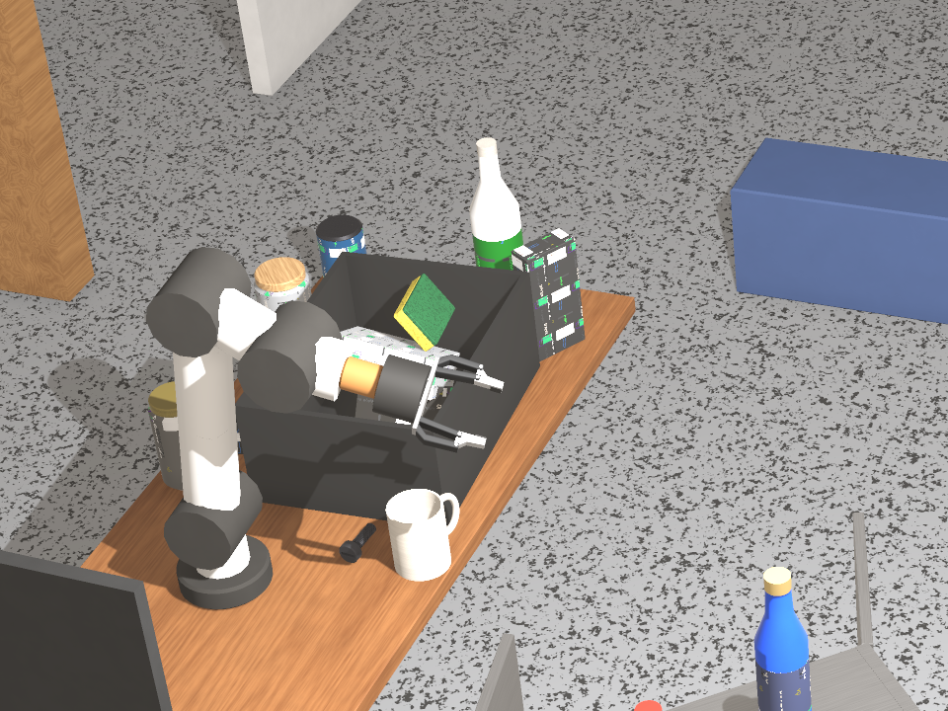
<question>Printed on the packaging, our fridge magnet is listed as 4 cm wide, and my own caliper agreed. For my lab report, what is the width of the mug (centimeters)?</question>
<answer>About 8 cm</answer>
